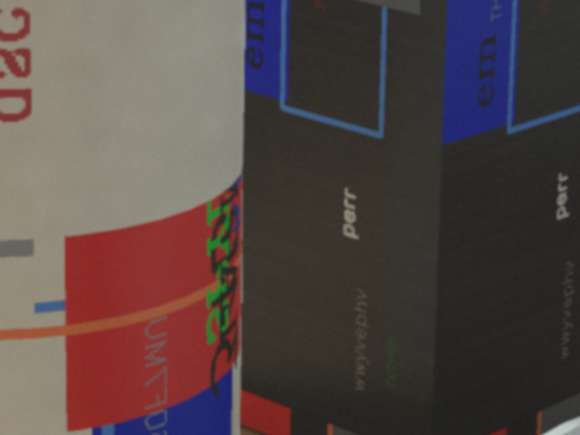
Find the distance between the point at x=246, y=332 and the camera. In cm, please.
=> 55.8 cm
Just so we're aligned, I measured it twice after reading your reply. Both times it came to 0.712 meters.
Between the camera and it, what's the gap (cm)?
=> 71.2 cm
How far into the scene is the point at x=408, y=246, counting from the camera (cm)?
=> 65.9 cm
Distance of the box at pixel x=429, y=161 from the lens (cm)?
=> 64.6 cm
